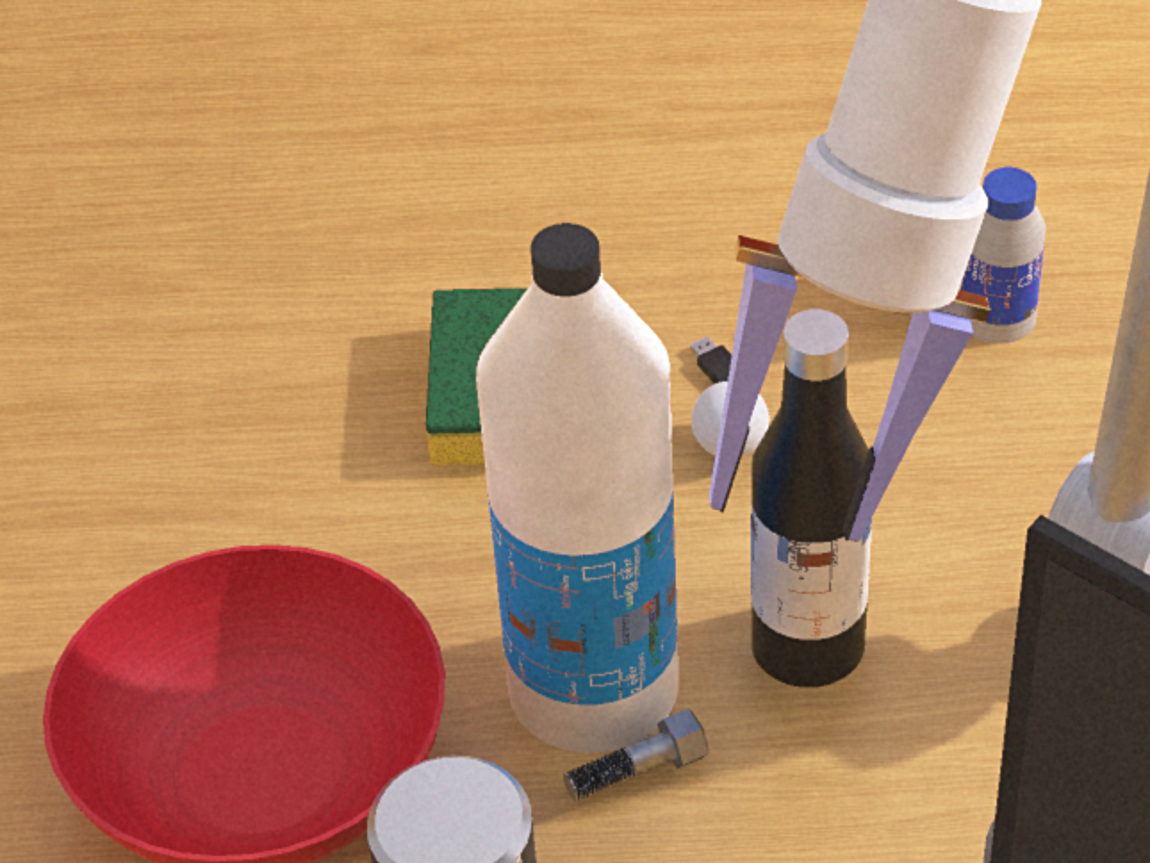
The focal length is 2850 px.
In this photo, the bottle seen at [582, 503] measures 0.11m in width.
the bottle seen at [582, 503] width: 0.11m
